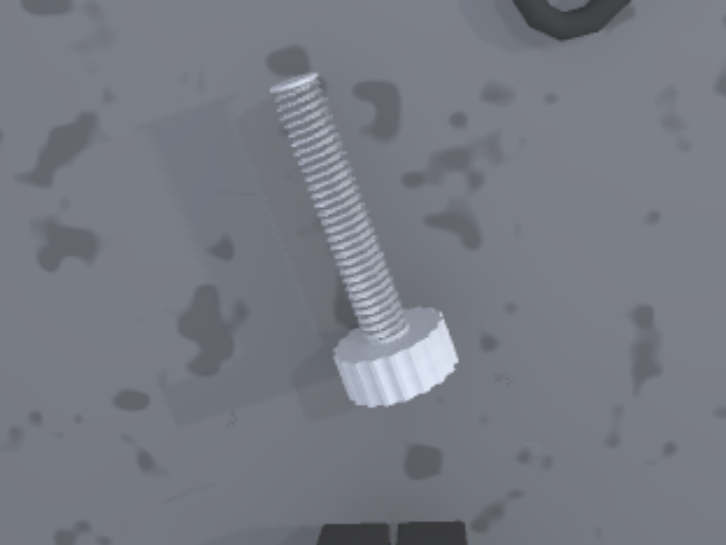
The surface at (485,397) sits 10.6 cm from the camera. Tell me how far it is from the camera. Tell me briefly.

The z-distance from the camera to the surface at (485,397) is 10.6 cm.

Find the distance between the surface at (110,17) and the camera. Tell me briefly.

The depth of the surface at (110,17) is 9.6 cm.

